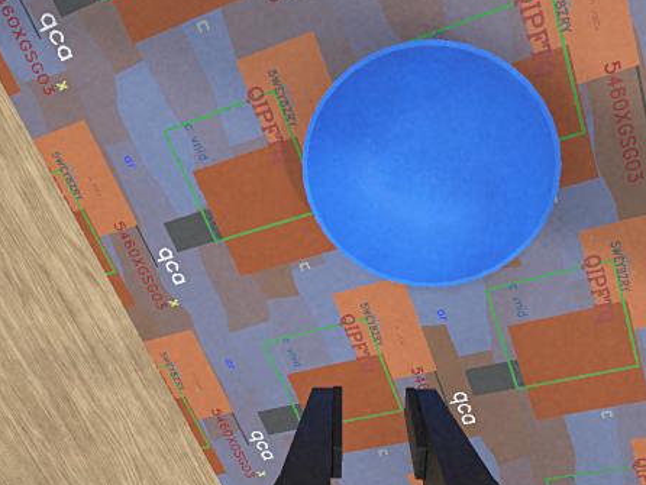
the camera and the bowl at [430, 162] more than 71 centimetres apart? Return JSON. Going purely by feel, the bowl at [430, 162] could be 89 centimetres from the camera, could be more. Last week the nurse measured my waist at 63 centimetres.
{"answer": false}
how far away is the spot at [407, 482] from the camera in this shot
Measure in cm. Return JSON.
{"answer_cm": 52}
